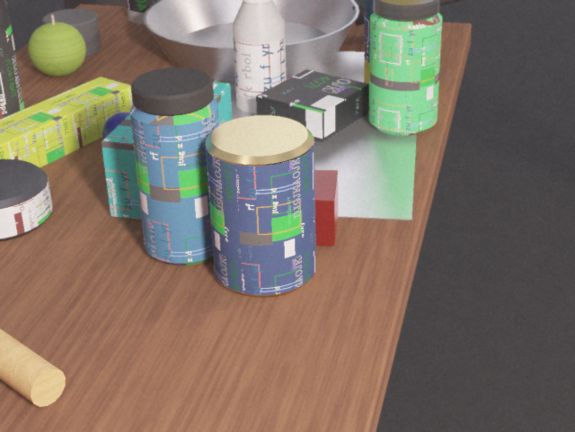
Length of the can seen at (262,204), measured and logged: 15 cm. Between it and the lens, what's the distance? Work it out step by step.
Actual size = 15.0 cm, as given
Opposite edges: (259, 116), (262, 297)
Size in the image = √((262 − 259)² + (297 − 116)²) = 181 px
Focal length ≈ 1010 px
Distance from the camera = focal length × actual size / size in the image = 1010 × 15.0 / 181 = 83.7 cm
